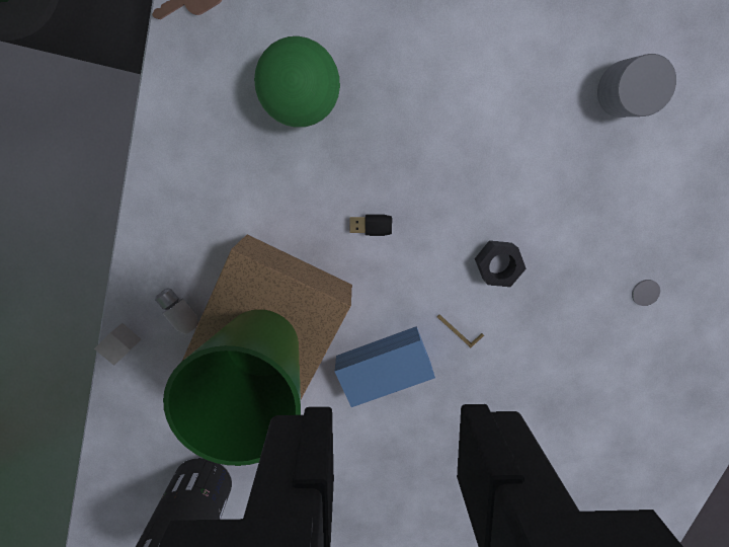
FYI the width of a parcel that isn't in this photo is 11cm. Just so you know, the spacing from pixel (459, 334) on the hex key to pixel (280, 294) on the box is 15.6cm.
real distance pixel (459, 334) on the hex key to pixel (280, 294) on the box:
15.6cm
